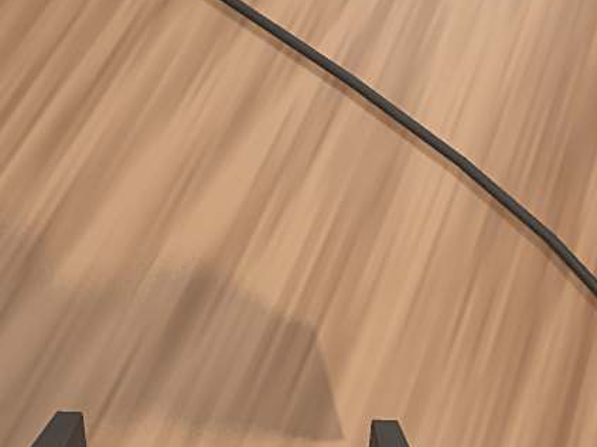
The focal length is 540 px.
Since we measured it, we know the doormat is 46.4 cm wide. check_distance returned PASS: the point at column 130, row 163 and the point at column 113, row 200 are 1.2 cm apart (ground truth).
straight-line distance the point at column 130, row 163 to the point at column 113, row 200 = 1.2 cm.
